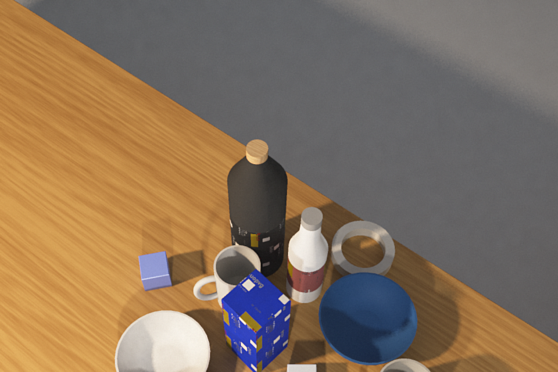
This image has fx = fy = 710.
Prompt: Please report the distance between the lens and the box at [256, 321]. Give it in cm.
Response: approximately 96.3 cm

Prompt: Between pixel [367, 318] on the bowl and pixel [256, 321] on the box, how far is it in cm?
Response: approximately 26.1 cm

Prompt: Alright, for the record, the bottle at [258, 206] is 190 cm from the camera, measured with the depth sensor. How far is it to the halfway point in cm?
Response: 95 cm

